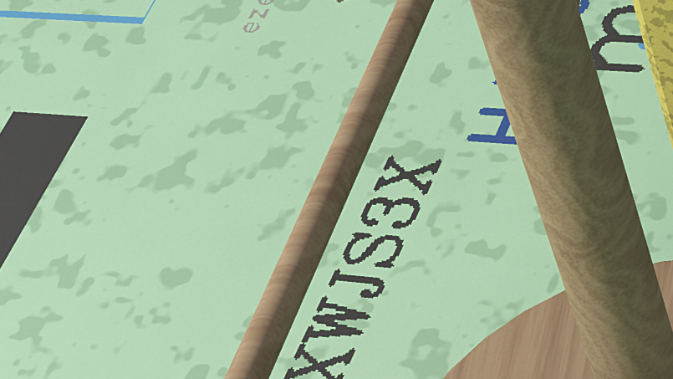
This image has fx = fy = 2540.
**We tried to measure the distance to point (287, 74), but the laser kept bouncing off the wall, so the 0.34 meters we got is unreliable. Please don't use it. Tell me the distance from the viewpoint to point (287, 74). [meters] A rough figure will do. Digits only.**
0.67

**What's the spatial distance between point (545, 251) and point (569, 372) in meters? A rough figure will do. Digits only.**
0.05

